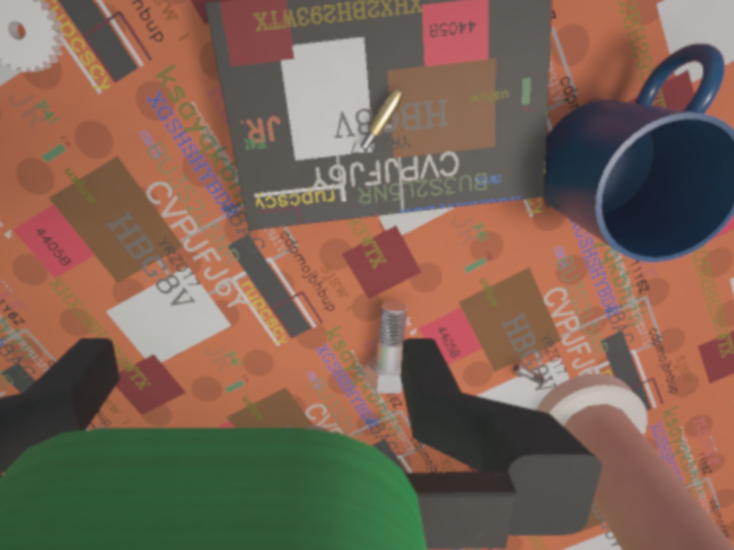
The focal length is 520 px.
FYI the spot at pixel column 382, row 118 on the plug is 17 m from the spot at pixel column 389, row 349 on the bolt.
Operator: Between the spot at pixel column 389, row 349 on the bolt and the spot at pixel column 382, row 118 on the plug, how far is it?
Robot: That 17 m doesn't fit this picture. I'd estimate 17 cm.
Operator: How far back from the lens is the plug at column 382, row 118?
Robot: 31 cm.
